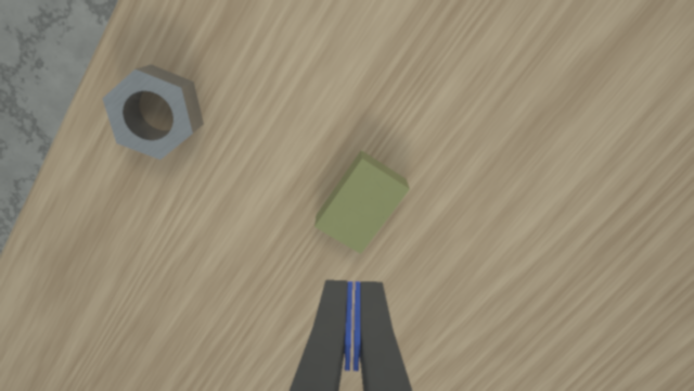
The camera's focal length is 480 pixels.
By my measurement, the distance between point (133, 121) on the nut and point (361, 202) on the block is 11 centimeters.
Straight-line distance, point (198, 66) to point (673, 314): 28.4 centimeters.
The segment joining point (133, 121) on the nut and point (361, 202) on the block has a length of 11 centimeters.
